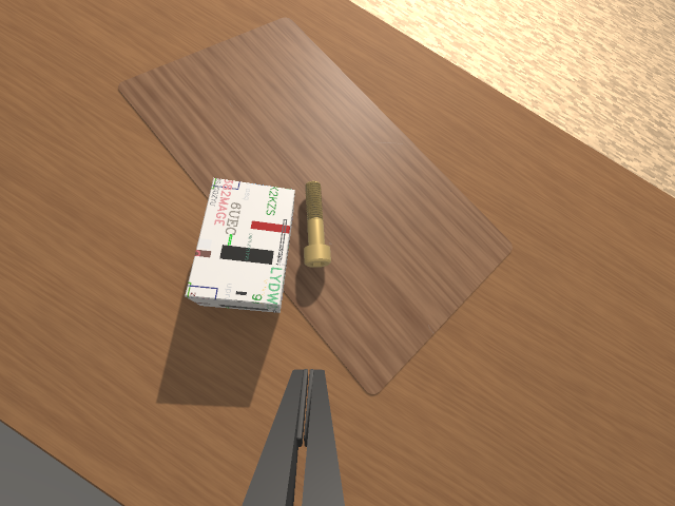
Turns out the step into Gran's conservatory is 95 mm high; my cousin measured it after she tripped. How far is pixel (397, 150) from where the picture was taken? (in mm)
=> ~347 mm.
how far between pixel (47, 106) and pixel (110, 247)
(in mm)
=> ~166 mm.
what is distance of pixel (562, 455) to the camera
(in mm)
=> ~268 mm.
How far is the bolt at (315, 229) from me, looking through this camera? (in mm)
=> ~275 mm.
